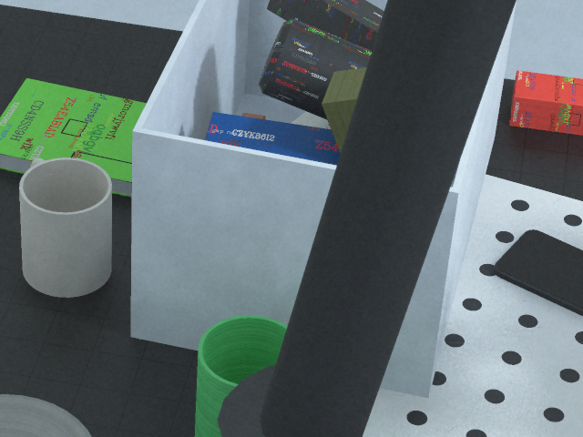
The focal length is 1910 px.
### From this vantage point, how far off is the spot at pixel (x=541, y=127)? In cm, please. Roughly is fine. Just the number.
190

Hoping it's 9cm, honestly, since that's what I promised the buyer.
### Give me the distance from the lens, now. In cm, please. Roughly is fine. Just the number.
190

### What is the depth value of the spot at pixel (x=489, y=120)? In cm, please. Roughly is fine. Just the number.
172

